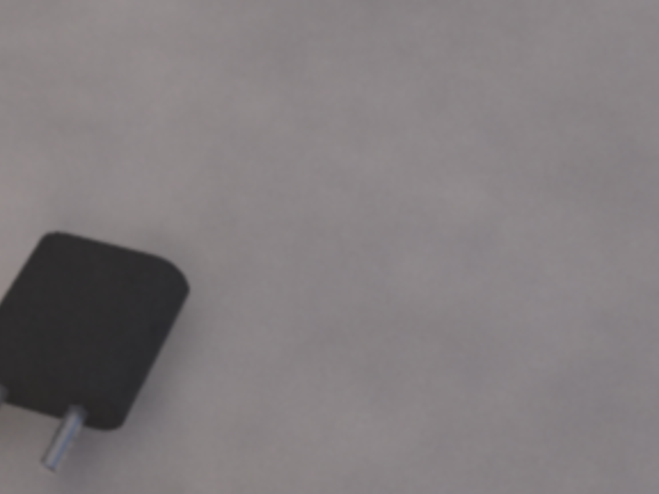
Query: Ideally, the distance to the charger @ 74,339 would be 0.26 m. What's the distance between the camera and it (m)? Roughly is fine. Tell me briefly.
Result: Depth: 0.23 m.
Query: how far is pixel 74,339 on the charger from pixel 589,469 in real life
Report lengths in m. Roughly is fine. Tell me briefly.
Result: Estimated: 0.11 m.
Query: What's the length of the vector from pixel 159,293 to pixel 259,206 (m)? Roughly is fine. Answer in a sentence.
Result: That's roughly 0.05 m.
